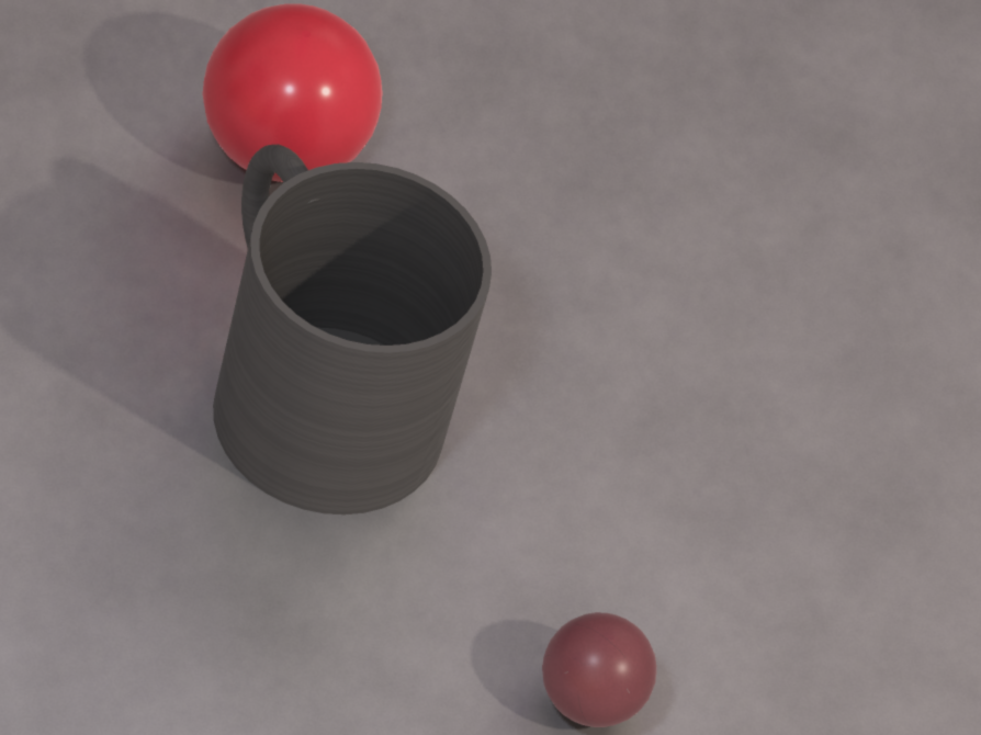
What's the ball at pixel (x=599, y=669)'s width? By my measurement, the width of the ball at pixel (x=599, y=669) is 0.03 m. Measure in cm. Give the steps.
True size = 3.0 cm (your figure)
Answer: 3.0 cm
